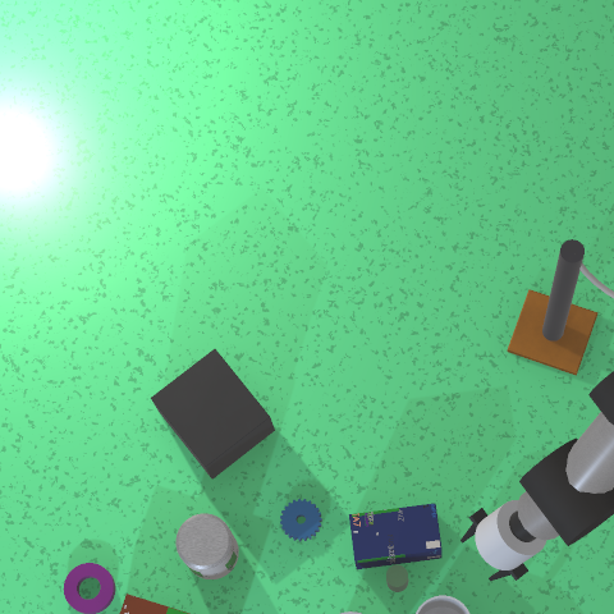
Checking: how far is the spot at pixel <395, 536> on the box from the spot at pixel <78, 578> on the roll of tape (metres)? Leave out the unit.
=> 0.44
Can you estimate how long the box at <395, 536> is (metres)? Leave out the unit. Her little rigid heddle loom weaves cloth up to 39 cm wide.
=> 0.12
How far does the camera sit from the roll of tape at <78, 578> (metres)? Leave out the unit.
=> 2.7
